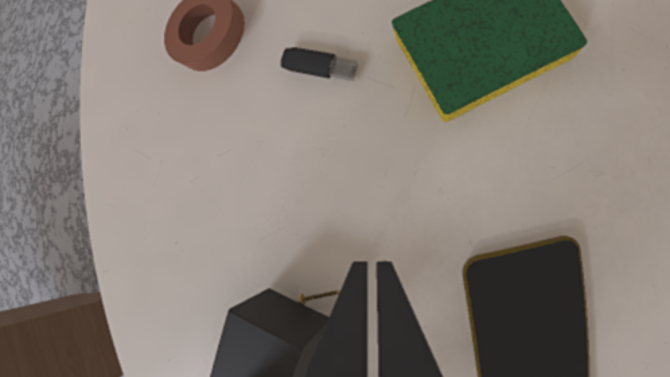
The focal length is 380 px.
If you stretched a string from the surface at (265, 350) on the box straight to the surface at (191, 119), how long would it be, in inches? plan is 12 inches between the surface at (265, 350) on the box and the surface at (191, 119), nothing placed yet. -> 6.5 inches
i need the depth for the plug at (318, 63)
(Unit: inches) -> 8.6 inches
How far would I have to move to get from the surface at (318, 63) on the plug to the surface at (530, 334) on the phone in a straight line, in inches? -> 8.1 inches
